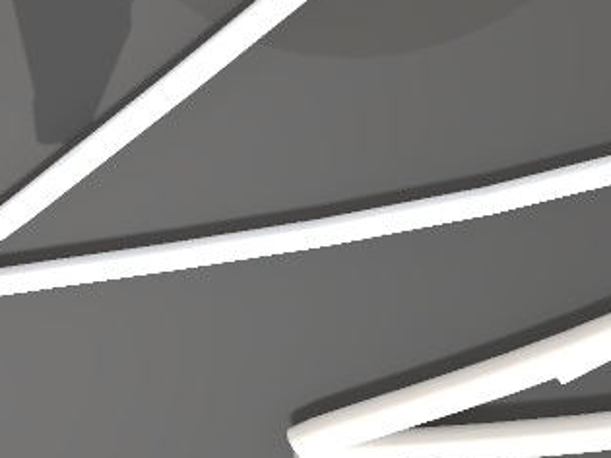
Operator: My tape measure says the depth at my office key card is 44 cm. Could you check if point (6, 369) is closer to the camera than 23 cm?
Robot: Yes
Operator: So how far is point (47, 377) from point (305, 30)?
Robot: It's about 7.2 cm.
